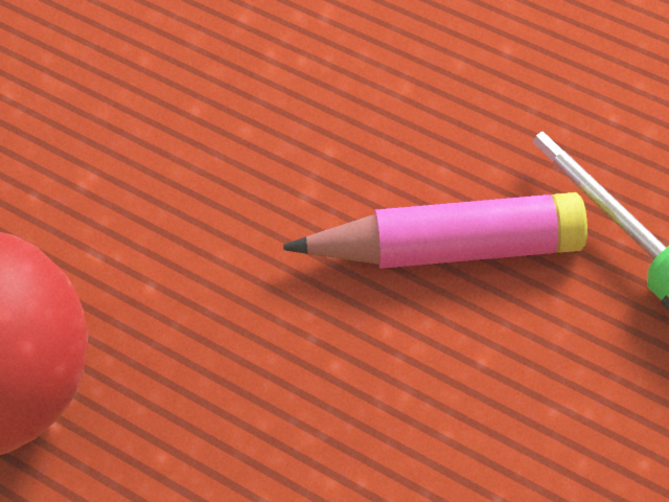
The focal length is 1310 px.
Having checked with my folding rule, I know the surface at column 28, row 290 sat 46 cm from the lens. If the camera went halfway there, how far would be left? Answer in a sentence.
Going by the figure you gave, it's 23 cm.
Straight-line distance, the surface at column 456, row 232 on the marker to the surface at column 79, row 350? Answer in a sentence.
Taking depth into account, the surface at column 456, row 232 on the marker and the surface at column 79, row 350 are 15.8 cm apart.
